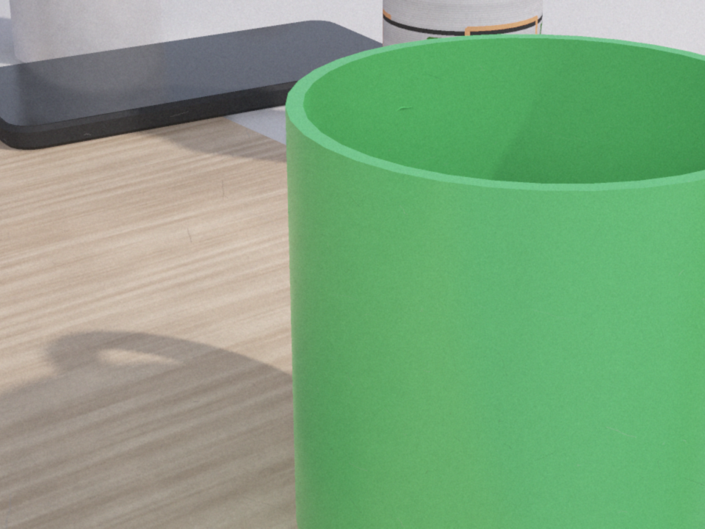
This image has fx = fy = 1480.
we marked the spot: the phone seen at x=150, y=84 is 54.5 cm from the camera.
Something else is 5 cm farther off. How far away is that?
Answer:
59.5 cm
